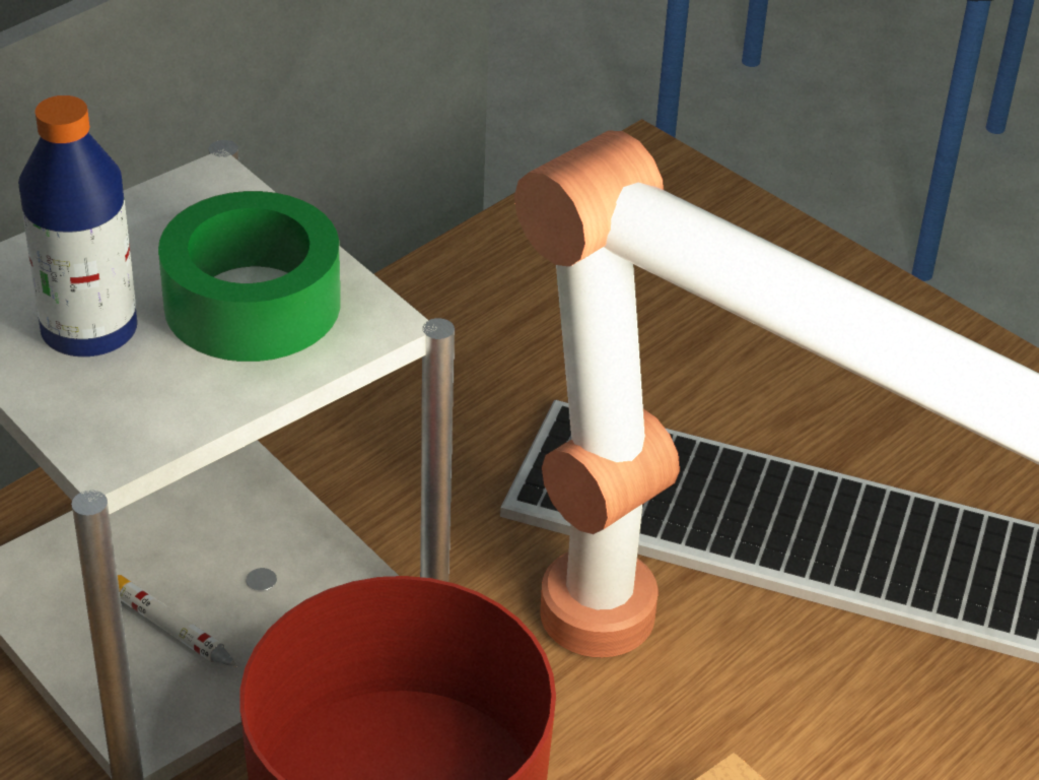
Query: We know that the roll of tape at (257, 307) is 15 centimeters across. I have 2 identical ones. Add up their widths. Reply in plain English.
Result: That comes to 30 centimeters.
